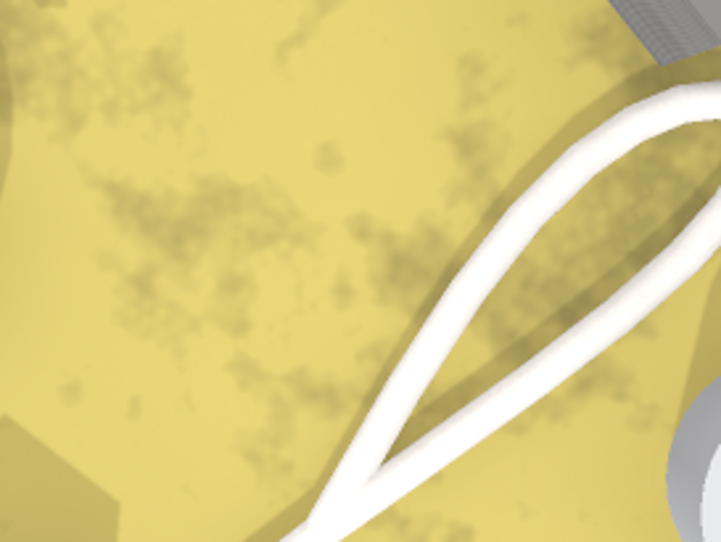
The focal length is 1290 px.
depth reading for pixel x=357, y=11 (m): 0.194
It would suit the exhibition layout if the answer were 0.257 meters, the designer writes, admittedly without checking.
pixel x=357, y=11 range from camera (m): 0.194
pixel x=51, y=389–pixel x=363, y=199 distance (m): 0.056
